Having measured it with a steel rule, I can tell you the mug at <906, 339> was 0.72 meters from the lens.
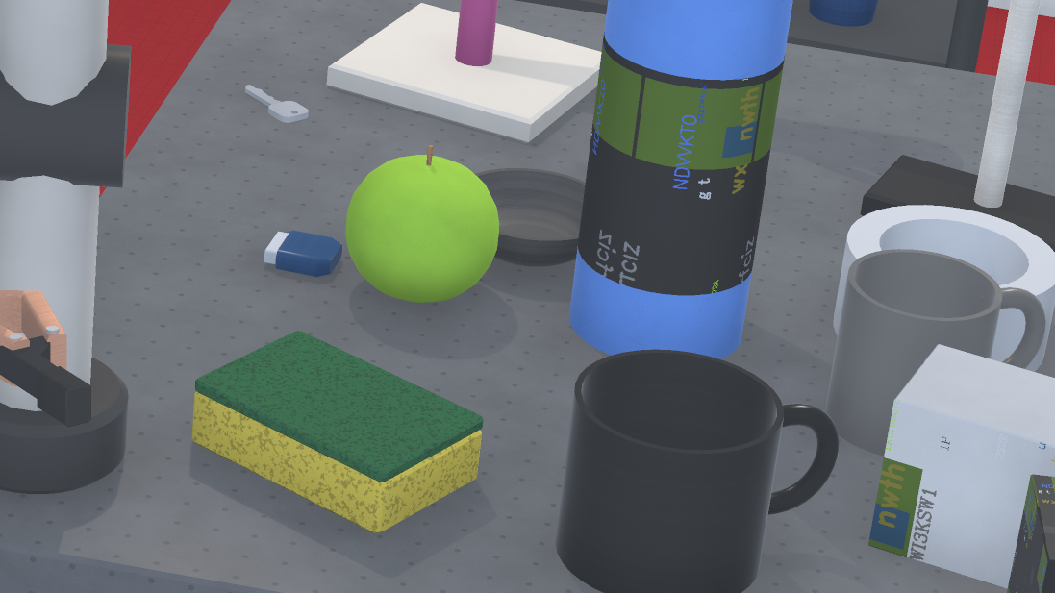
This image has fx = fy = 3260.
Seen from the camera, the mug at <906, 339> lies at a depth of 0.72 meters.
